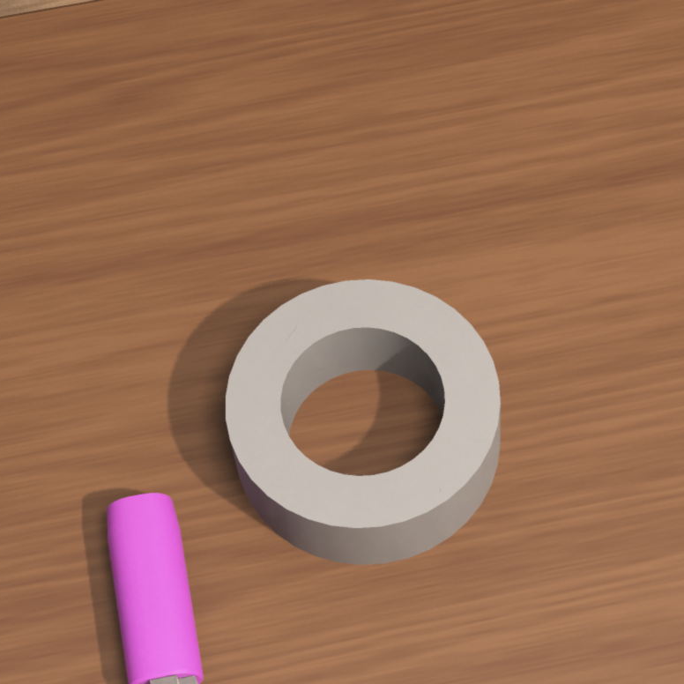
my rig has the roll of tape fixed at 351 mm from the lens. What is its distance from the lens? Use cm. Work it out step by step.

Distance = 35.1 cm (from the question)
There's nothing to calculate: the depth is 35.1 cm.
